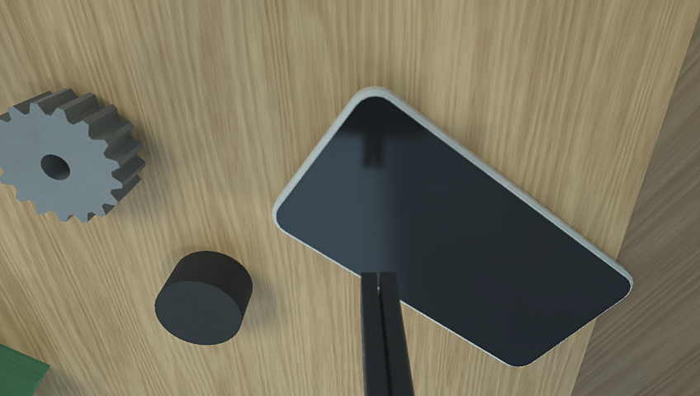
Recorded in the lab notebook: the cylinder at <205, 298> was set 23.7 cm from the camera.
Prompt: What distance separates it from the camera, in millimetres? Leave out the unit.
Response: 237

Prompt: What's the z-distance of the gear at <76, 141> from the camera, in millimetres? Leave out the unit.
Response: 196

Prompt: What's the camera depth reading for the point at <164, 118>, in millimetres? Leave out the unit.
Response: 215

